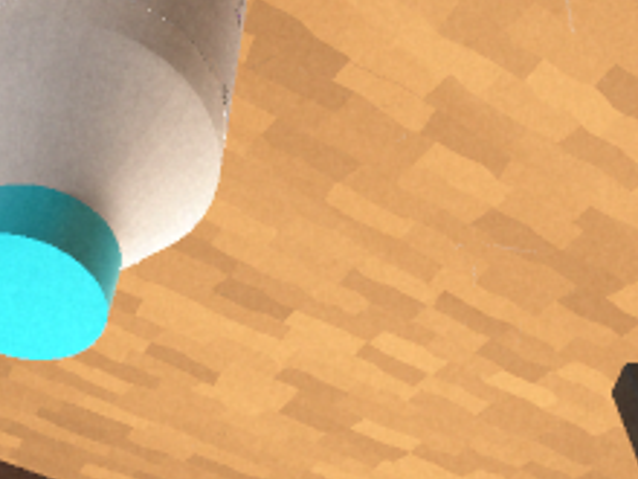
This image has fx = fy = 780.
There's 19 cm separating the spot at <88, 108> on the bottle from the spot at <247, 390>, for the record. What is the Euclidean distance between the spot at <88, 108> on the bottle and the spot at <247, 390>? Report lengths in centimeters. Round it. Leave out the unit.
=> 19
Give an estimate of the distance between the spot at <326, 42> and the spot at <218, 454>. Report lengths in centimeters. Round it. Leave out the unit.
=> 18
